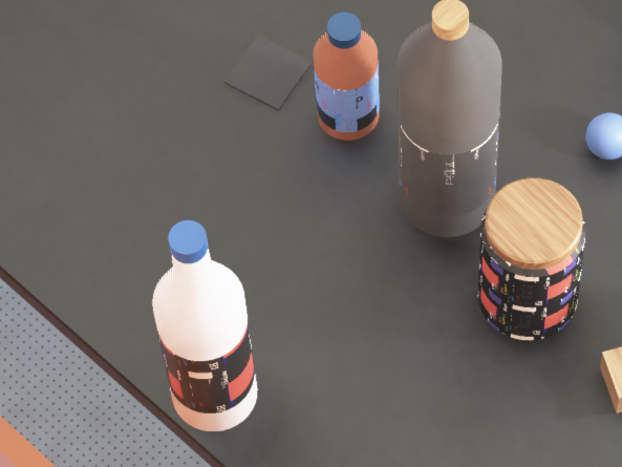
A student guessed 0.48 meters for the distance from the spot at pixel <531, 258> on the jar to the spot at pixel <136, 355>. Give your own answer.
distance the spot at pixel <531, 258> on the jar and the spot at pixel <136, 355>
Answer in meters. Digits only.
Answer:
0.38
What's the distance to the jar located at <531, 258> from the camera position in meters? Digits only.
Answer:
2.2
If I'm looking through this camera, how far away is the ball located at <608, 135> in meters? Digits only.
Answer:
2.38
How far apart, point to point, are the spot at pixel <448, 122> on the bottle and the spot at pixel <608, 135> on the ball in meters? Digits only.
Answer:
0.24
